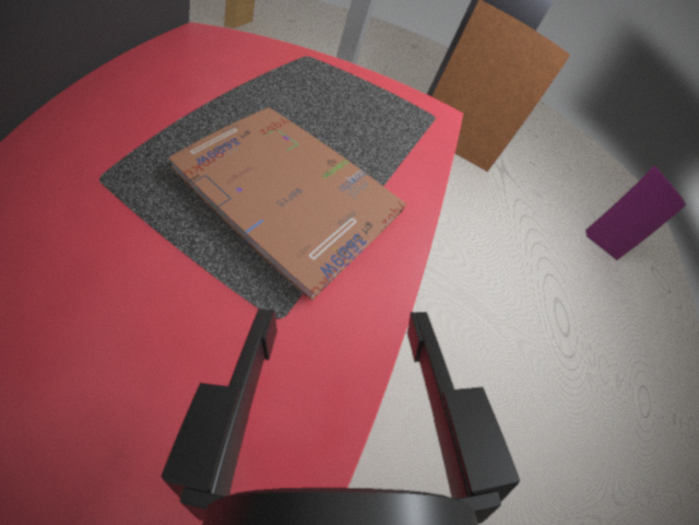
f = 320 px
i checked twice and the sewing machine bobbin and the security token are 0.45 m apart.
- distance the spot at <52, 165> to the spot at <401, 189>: 0.458 m
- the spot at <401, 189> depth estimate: 0.371 m
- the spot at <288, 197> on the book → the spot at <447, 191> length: 1.648 m
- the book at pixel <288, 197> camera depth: 0.303 m
